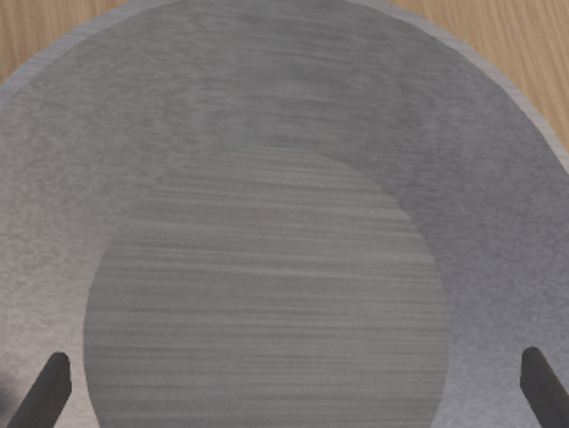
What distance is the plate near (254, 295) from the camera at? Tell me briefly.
The plate near (254, 295) has a depth from the camera of 161 millimetres.
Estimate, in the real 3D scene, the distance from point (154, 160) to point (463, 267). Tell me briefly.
The vector from point (154, 160) to point (463, 267) has a length of 74 millimetres.
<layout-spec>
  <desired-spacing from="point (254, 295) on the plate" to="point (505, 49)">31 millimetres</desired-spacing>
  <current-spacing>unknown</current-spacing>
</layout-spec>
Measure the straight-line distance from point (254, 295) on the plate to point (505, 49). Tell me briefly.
The straight-line distance between point (254, 295) on the plate and point (505, 49) is 94 millimetres.
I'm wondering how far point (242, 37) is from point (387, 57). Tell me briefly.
The 3D distance between point (387, 57) and point (242, 37) comes to 33 millimetres.
